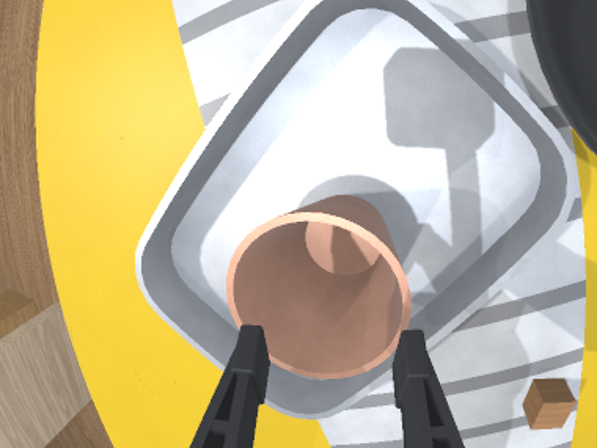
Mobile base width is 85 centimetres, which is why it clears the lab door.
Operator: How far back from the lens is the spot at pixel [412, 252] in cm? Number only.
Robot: 19
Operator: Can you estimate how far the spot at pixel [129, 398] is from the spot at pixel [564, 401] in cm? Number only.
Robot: 37.5
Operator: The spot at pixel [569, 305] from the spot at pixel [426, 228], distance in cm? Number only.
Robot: 11
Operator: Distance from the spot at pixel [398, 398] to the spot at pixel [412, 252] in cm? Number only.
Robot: 11.4
